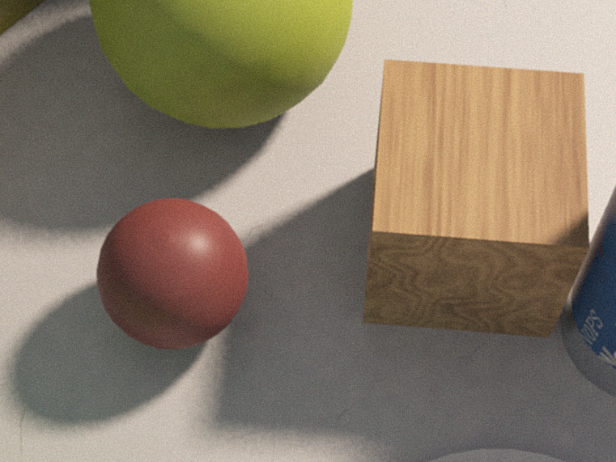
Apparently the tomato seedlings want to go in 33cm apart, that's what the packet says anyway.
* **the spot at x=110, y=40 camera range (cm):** 32.2
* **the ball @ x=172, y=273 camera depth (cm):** 29.2
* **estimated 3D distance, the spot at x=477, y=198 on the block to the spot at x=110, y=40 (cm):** 11
